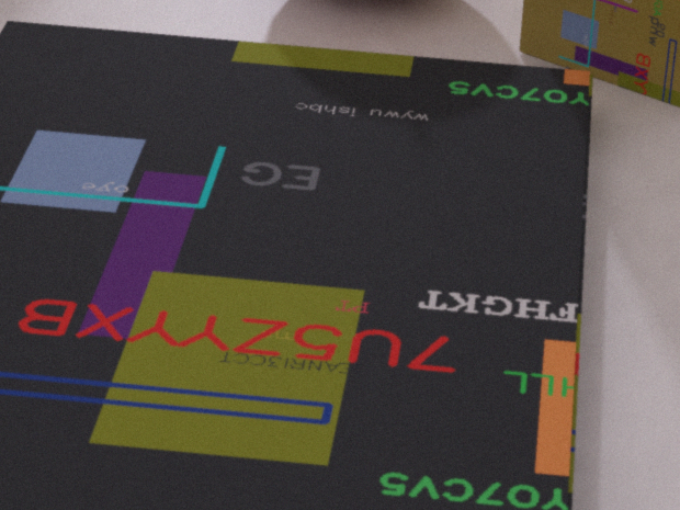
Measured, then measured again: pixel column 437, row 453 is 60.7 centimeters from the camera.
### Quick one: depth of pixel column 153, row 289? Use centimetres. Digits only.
67.4

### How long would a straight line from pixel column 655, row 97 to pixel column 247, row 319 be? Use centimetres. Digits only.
23.1

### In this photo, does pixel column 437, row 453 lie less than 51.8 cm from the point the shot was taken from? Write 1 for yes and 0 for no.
0

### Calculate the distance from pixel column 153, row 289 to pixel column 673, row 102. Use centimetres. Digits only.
23.8

